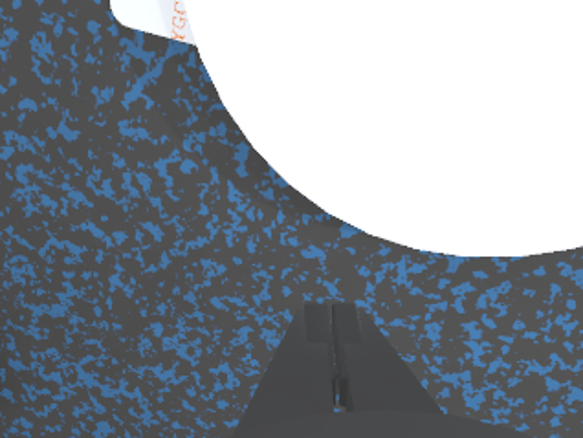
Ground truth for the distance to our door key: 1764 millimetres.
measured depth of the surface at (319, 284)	257 millimetres
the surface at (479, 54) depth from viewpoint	200 millimetres
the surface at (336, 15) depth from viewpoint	206 millimetres
